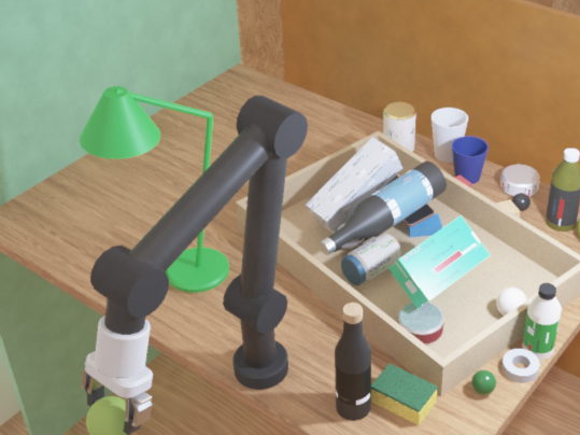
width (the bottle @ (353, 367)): 0.06 m
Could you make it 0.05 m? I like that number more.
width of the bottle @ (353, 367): 0.06 m
